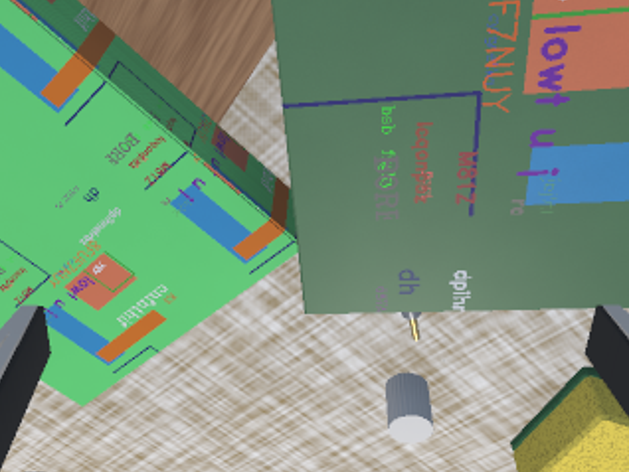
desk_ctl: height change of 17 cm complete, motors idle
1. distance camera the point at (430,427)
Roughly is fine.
Maybe 38 cm.
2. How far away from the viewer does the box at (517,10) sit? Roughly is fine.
Roughly 19 cm from the viewpoint.
